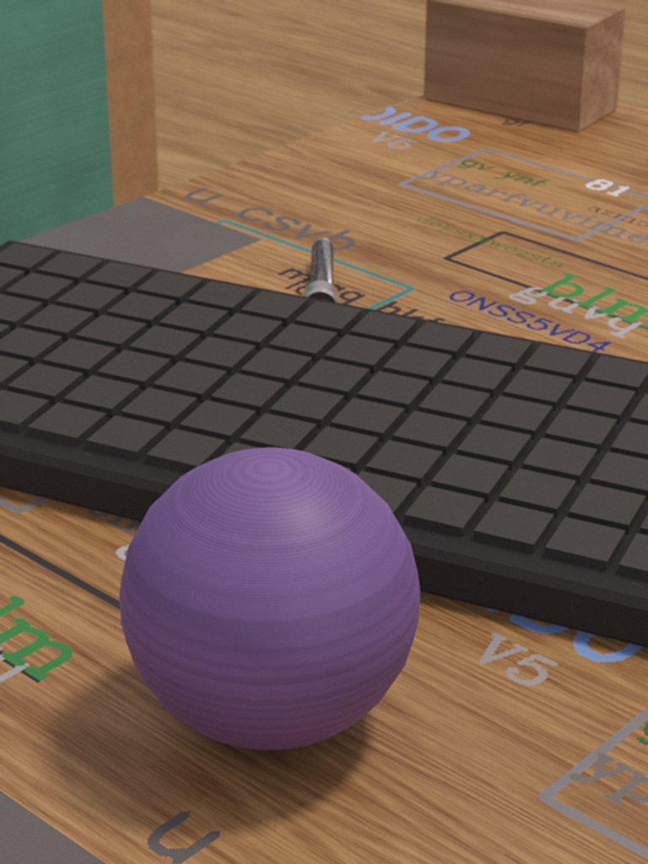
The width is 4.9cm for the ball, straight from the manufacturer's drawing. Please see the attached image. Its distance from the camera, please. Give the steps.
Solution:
Actual span: about 4.9 cm (as stated)
Edges: (163, 493), (376, 705)
Apparent span = sqrt((376 - 163)^2 + (705 - 493)^2) = 301 px
Focal length: about 1830 px
Depth = focal length * actual span / apparent span = 1830 * 4.9 / 301 = 29.8 cm
